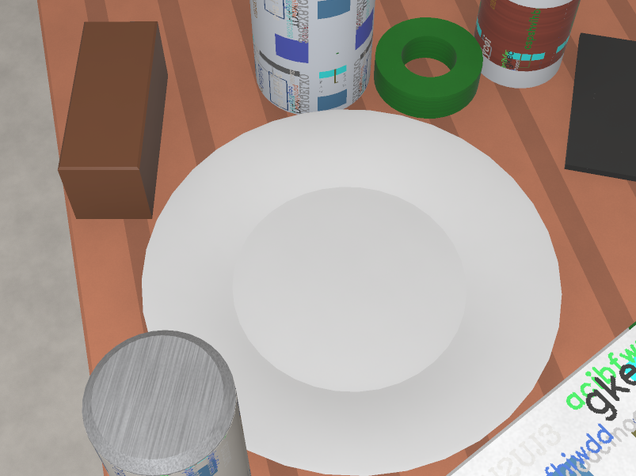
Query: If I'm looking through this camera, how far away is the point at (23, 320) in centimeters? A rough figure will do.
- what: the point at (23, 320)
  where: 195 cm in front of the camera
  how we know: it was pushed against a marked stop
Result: You said it's 195 cm.
